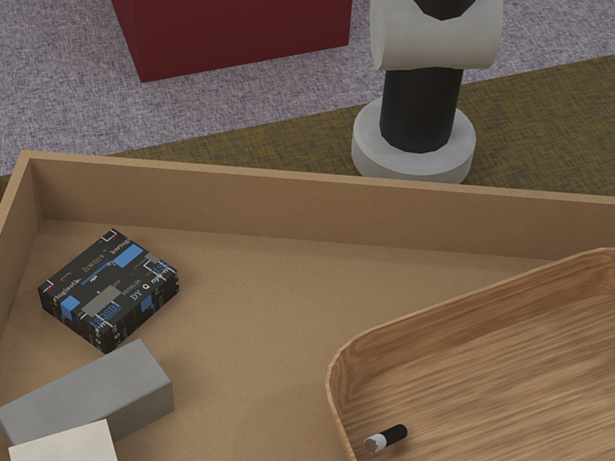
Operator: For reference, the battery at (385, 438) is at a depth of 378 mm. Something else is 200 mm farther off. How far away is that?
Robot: 578 mm
